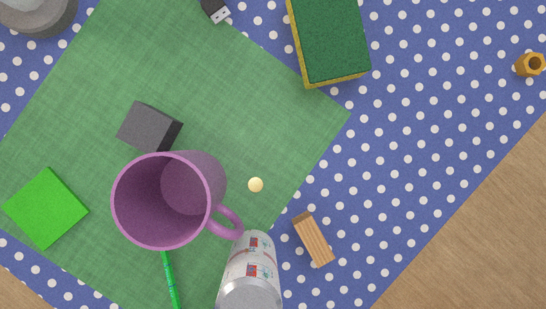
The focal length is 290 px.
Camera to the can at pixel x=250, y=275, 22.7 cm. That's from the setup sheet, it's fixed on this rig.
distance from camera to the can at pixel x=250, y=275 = 22.7 cm.
